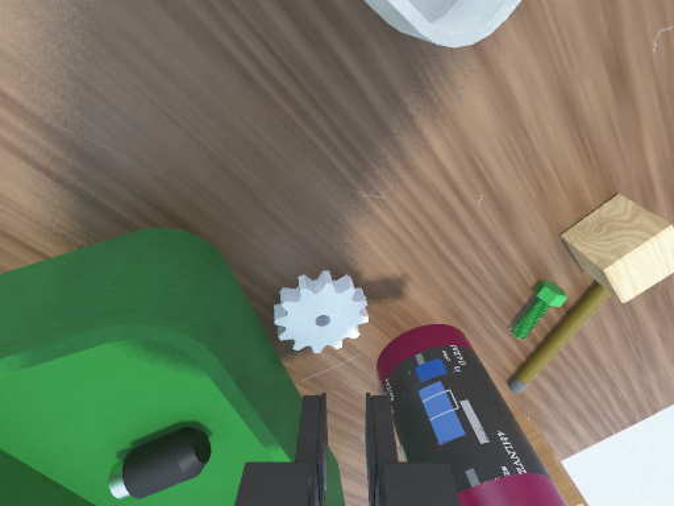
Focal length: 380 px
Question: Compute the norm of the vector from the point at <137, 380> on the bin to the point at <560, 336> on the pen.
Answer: 22.7cm.

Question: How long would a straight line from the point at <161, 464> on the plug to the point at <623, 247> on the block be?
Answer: 23.7cm.

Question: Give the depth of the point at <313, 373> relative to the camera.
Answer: 20.9cm.

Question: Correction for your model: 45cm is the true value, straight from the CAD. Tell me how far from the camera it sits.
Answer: 45cm.

